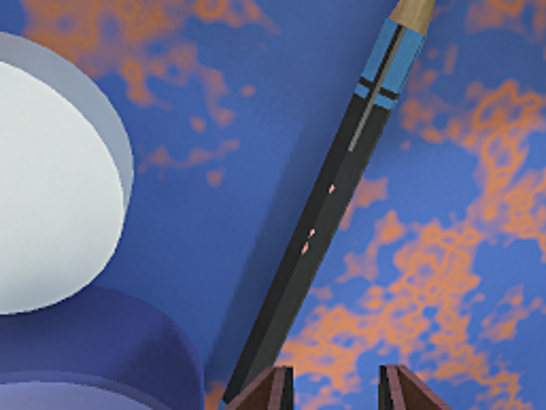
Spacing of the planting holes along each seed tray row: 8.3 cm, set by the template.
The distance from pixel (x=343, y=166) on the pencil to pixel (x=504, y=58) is 3.8 cm.
